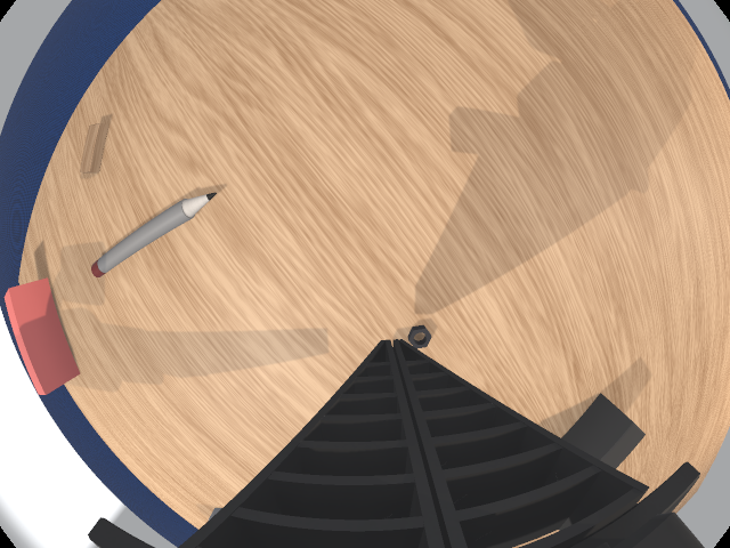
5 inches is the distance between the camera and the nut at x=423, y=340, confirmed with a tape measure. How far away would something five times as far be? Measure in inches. 25 inches.
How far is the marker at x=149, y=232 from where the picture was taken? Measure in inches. 4.5 inches.
